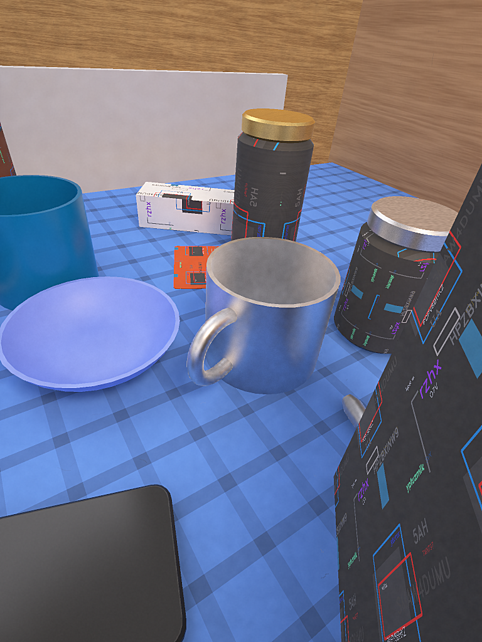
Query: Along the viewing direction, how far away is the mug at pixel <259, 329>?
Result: roughly 21.9 centimetres
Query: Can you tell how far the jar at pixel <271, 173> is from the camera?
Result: roughly 30.7 centimetres
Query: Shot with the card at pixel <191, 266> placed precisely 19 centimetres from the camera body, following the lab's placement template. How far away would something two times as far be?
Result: 38 centimetres
